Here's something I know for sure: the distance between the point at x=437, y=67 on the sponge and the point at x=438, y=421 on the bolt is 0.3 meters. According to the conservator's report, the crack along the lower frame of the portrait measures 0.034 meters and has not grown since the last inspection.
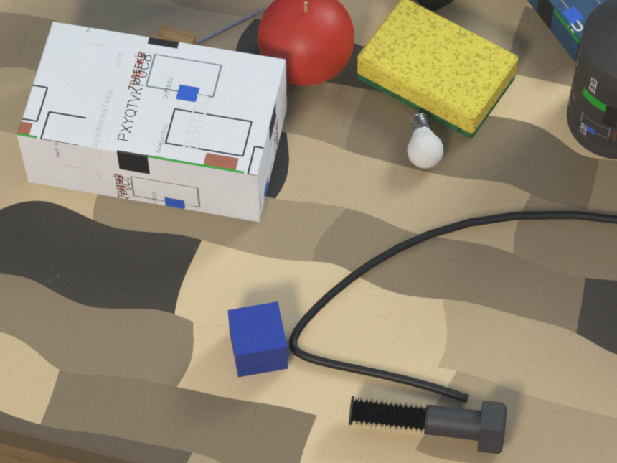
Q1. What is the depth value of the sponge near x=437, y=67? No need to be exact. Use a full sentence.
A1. In camera coordinates, the sponge near x=437, y=67 has a depth of 1.6 meters.

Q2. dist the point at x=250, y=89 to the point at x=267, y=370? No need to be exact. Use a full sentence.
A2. In the real scene, the point at x=250, y=89 and the point at x=267, y=370 are separated by 0.2 meters, point to point.

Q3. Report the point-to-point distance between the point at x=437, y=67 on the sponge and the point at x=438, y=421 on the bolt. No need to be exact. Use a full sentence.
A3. The Euclidean distance from the point at x=437, y=67 on the sponge to the point at x=438, y=421 on the bolt measures 0.3 meters.

